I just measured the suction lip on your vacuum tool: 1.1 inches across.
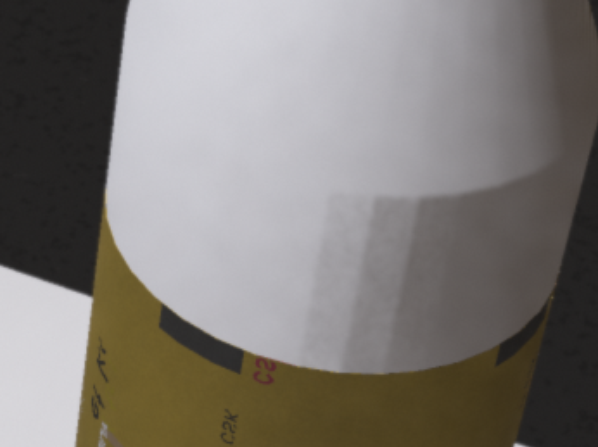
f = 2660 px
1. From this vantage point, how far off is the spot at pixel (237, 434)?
16.6 inches
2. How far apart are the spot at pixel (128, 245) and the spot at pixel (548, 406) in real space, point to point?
61.9 inches
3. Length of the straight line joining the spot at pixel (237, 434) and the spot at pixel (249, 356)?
0.7 inches
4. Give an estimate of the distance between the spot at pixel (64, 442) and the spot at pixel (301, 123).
9.1 inches
